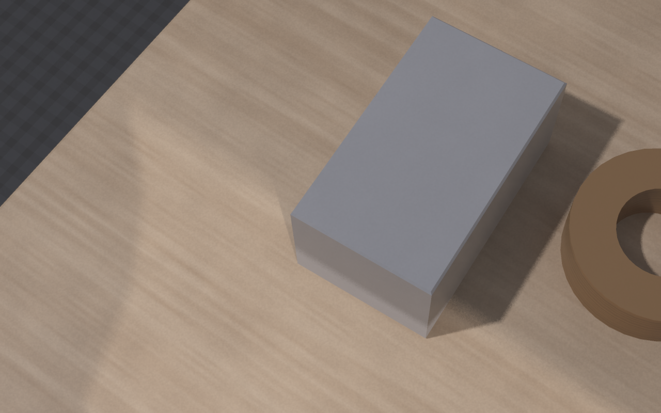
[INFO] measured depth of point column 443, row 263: 343 mm
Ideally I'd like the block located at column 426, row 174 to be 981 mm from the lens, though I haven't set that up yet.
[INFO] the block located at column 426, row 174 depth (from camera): 356 mm
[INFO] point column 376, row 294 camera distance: 367 mm
